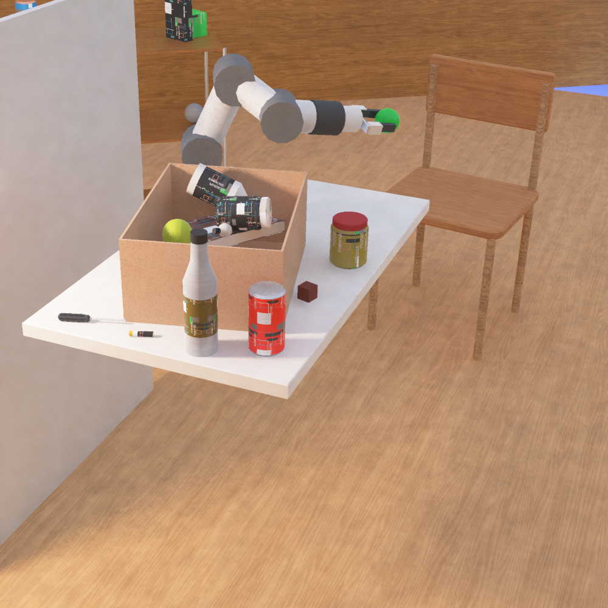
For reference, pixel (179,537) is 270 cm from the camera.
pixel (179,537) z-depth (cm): 270
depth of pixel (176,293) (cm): 201
